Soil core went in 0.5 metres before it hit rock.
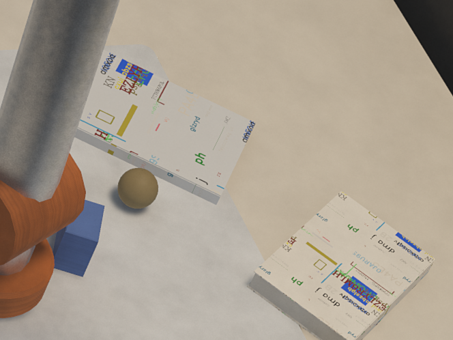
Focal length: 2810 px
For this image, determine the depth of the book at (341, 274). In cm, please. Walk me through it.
True size ≈ 12.2 cm
Endpoints: (292, 236), (391, 309)
Size in pixels = sqrt((391 - 292)^2 + (309 - 236)^2) = 123 px
Depth = focal length * true size / size in pixels = 2810 * 12.2 / 123 = 278.7 cm
